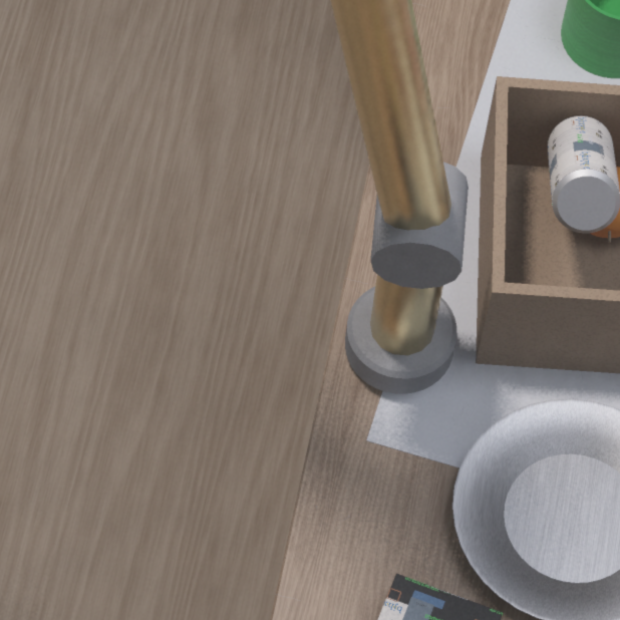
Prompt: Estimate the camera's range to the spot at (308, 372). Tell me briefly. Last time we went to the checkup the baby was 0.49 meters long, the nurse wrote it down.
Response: In camera coordinates, the spot at (308, 372) has a depth of 3.1 meters.

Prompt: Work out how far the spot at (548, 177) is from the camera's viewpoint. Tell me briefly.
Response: The camera is separated from the spot at (548, 177) by 2.15 meters.

